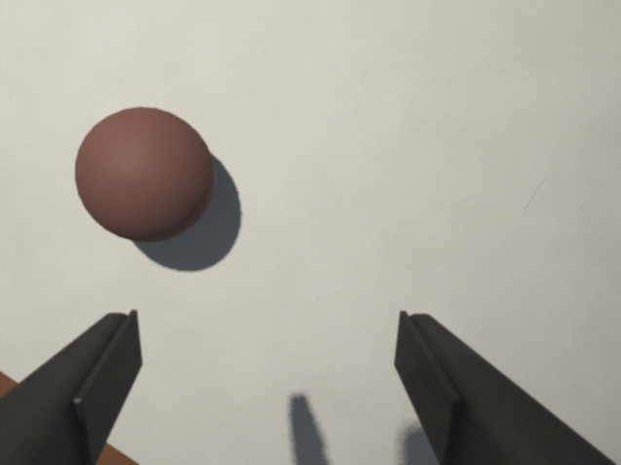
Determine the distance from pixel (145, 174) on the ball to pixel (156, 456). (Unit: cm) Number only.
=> 19.4
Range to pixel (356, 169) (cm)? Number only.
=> 25.3
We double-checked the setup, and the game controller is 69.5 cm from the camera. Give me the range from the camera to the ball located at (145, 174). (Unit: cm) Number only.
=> 17.5
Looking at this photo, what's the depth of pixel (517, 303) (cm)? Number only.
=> 28.1
